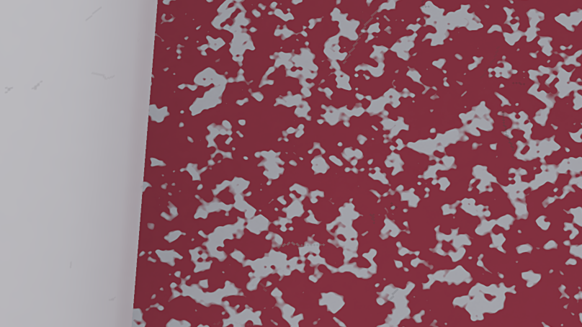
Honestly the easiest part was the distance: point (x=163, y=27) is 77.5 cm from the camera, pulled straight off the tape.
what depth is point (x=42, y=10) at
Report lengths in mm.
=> approximately 448mm
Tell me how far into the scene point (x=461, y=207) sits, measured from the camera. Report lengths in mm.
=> approximately 754mm
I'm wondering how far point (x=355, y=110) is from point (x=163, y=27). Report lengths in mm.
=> approximately 45mm
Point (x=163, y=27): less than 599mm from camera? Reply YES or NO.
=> NO
